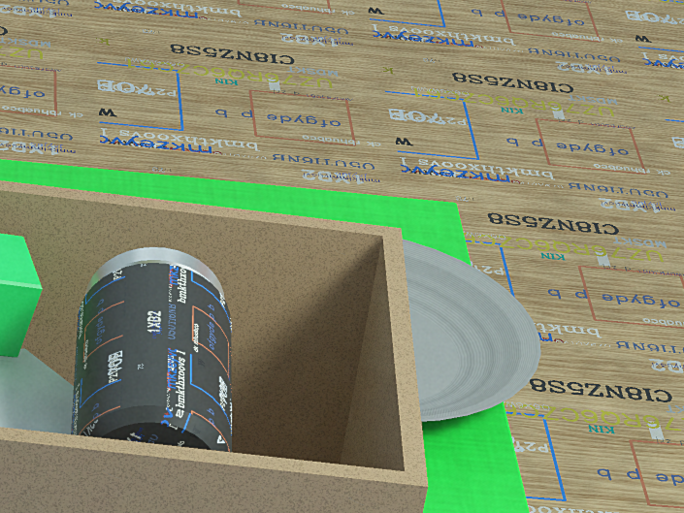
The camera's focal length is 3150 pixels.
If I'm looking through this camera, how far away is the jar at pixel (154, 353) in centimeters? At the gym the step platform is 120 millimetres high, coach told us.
Estimated at 160cm.

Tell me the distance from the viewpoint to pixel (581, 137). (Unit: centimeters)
392cm or so.

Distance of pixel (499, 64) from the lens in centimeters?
About 406cm.

